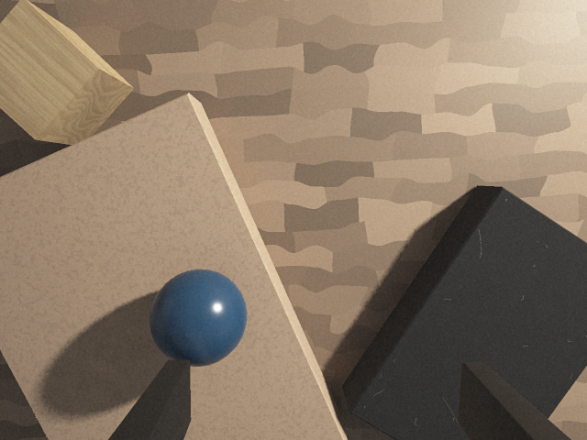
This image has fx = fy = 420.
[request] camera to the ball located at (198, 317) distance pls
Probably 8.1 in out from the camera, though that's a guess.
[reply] 6.1 in
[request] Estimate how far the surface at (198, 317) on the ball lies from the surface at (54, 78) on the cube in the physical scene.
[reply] 4.5 in
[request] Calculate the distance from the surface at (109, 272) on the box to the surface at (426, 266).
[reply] 6.2 in
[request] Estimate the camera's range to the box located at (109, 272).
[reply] 7.6 in
